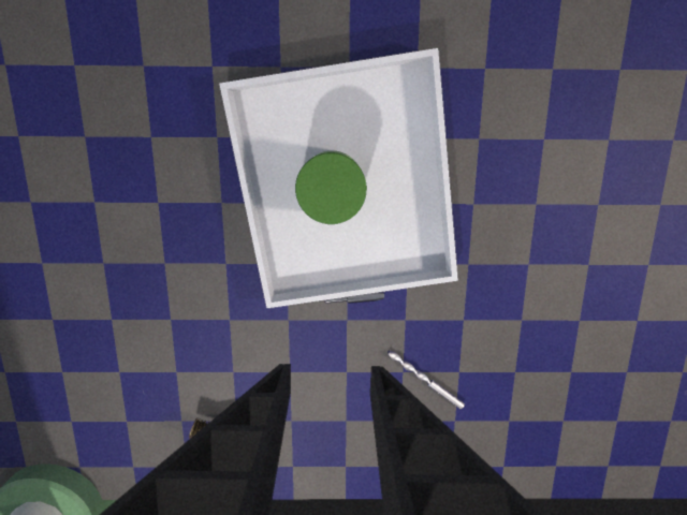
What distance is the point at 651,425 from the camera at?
14.9 in

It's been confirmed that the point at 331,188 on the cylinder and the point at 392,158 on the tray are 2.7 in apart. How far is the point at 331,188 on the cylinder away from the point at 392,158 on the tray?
2.7 in

